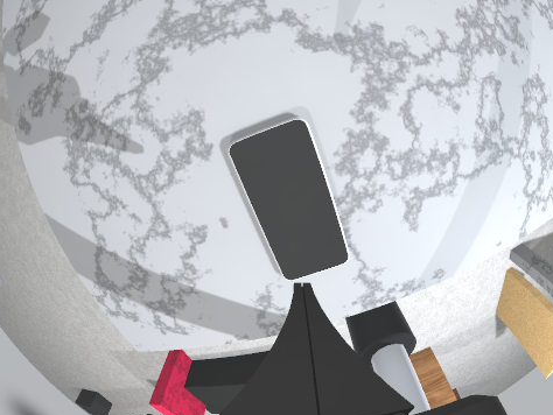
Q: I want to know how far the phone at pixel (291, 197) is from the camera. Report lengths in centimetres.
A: 21.3 centimeters.
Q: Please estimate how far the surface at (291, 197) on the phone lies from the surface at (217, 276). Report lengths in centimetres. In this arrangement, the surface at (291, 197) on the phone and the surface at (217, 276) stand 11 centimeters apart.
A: 11 centimeters.
